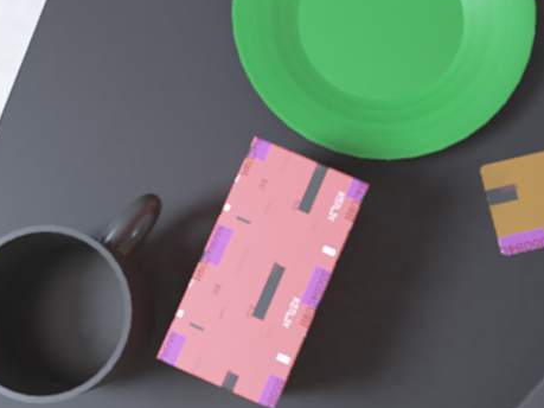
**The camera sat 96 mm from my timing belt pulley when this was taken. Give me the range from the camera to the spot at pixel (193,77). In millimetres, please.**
Depth: 535 mm.

